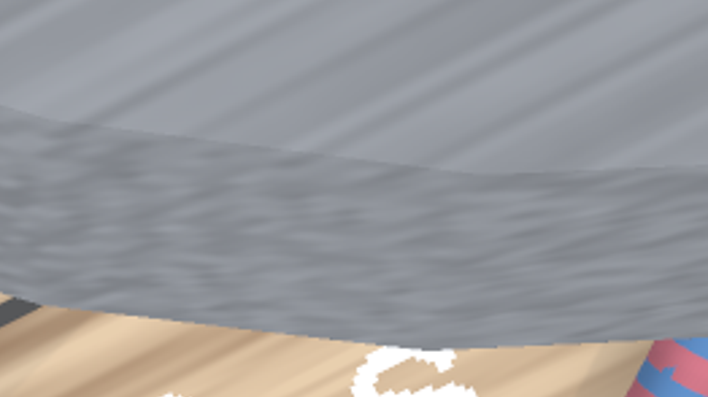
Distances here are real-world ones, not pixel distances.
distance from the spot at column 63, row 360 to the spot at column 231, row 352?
1.7 centimetres.
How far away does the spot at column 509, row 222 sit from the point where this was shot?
1.9 centimetres.
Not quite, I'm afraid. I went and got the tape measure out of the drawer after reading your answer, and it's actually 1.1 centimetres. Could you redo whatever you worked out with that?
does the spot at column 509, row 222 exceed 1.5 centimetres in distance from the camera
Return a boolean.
False
